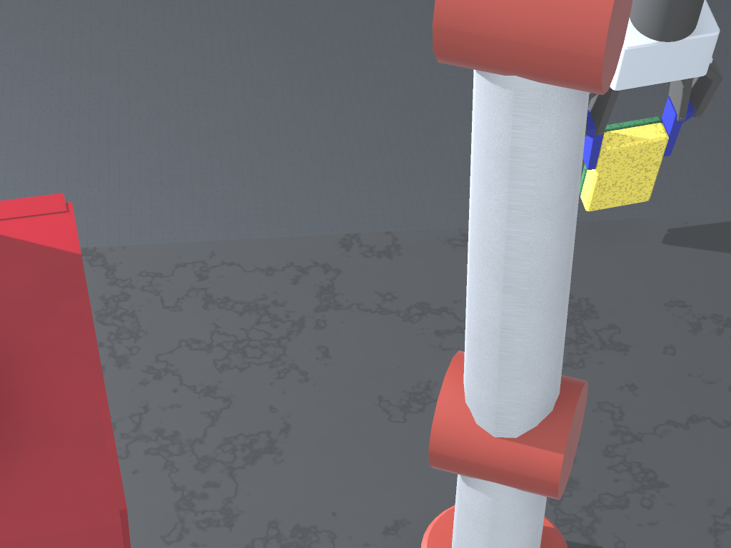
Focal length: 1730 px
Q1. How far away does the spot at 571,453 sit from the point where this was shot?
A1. 112.8 cm

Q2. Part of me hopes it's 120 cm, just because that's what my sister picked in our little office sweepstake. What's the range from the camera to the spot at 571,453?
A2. 112.8 cm

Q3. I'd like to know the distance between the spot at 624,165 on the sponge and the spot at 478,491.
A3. 43 cm

